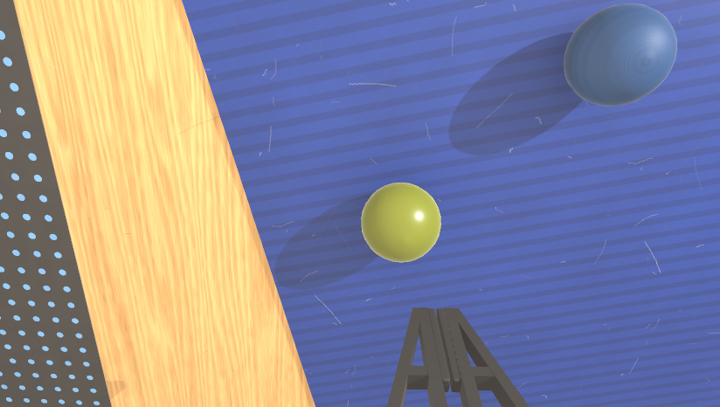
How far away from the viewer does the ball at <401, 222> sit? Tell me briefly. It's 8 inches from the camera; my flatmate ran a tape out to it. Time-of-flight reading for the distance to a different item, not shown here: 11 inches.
Depth: 8 inches.
